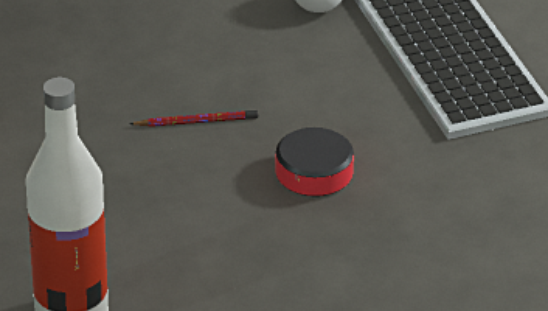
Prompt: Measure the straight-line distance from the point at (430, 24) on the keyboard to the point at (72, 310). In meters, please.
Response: The segment joining the point at (430, 24) on the keyboard and the point at (72, 310) has a length of 0.65 m.

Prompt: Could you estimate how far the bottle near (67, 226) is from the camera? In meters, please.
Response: Measured from the camera, the bottle near (67, 226) is 2.46 m away.

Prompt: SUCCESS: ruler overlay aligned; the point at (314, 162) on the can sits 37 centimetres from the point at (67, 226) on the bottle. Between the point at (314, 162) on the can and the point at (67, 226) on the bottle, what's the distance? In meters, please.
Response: The point at (314, 162) on the can and the point at (67, 226) on the bottle are 0.37 m apart.

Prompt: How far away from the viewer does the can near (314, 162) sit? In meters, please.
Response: The can near (314, 162) has a depth from the camera of 2.72 m.

